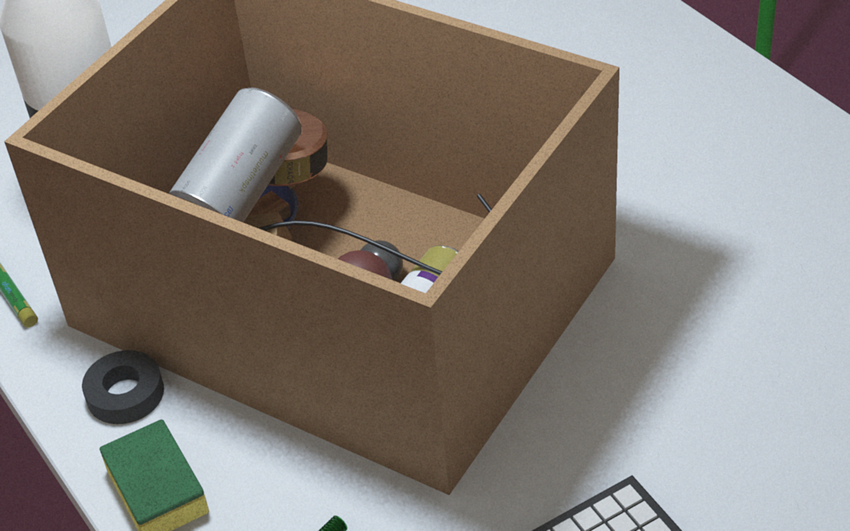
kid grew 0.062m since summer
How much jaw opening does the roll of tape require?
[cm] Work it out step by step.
Depth ≈ 131.6 cm
Endpoints: (85, 399), (160, 374)
Span in the image = √((160 − 85)² + (399 − 374)²) = 79 px
Focal length ≈ 1550 px
Real span = depth × span in the image ÷ focal length = 131.6 × 79 ÷ 1550 = 6.7 cm
